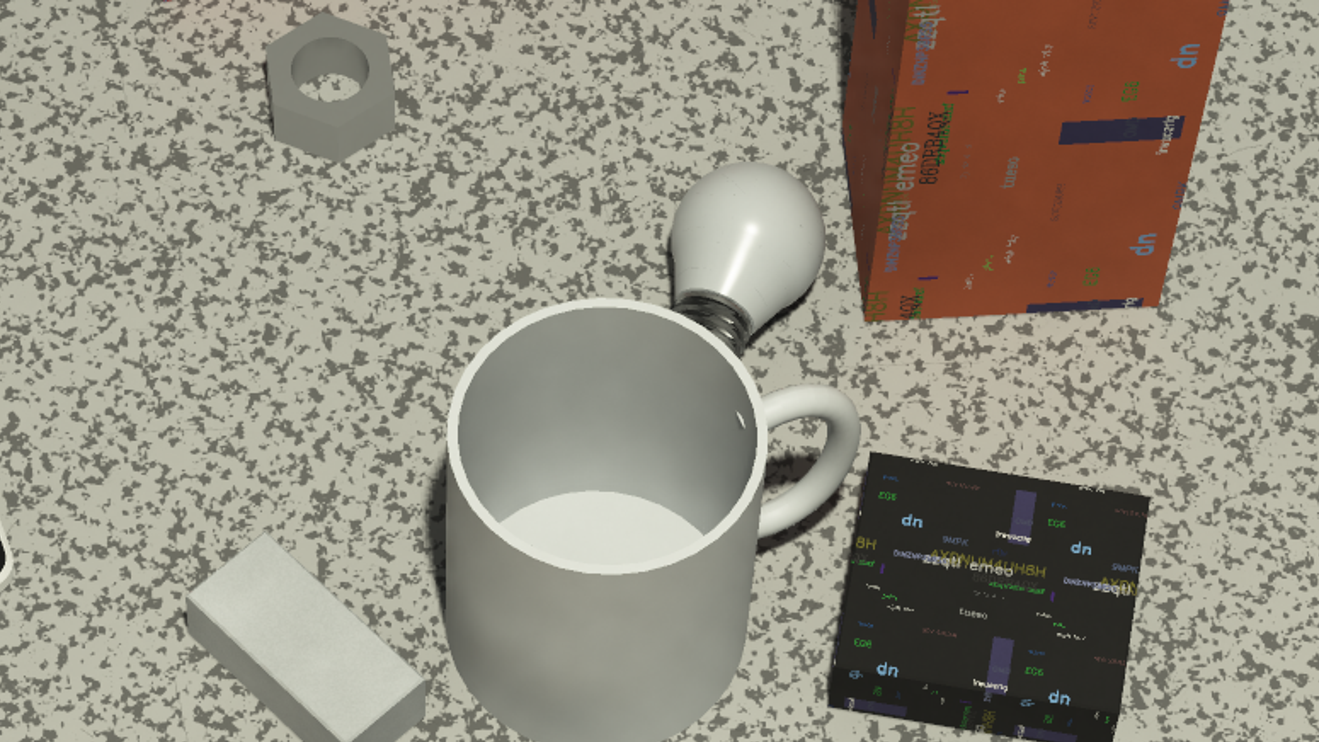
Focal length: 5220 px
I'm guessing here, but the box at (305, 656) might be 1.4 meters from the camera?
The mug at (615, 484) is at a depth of 1.6 meters.
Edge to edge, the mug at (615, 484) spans 0.1 meters.
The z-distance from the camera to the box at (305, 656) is 1.5 meters.
